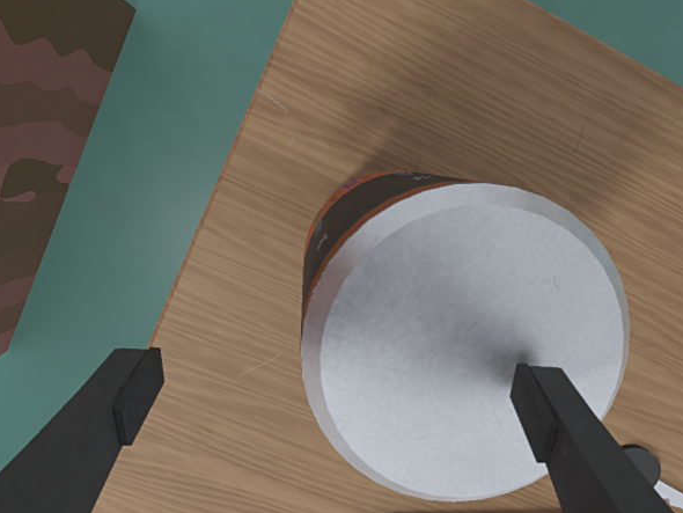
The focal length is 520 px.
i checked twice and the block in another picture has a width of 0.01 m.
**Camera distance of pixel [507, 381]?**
0.111 m

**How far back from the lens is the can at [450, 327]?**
0.108 m

